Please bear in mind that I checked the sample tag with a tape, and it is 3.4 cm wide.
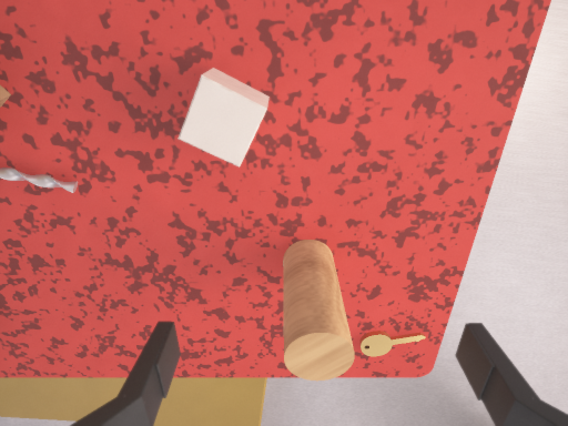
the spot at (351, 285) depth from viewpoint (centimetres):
24
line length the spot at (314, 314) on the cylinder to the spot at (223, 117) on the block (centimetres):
10
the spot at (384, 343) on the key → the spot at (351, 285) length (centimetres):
6
